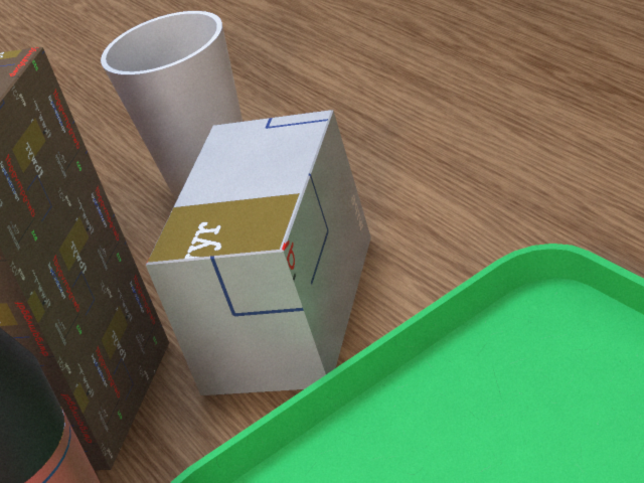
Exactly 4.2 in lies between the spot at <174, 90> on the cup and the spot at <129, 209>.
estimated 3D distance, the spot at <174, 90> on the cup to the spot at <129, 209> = 4.2 in.
